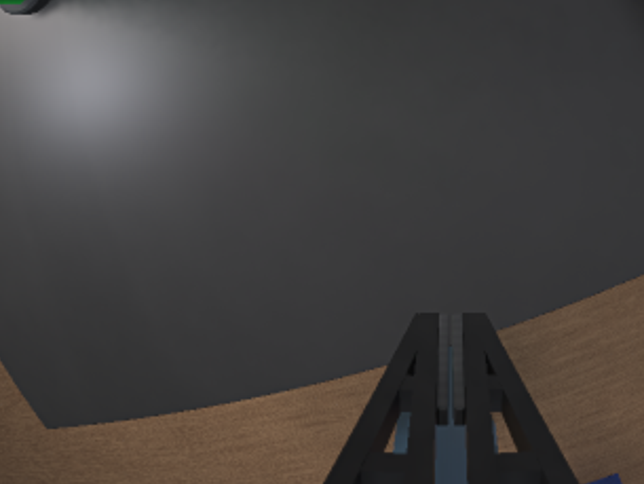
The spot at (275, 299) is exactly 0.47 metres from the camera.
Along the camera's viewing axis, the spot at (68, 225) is 0.5 metres out.
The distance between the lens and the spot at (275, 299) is 0.47 metres.
